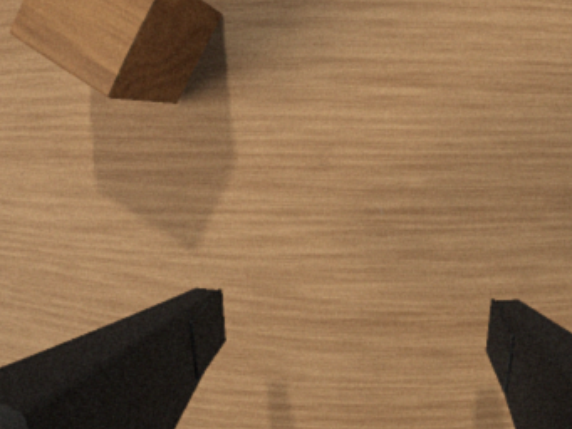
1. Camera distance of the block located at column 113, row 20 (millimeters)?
119 millimetres
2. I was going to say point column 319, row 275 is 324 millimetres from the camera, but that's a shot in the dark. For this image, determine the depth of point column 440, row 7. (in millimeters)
146 millimetres
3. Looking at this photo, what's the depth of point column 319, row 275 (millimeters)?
171 millimetres
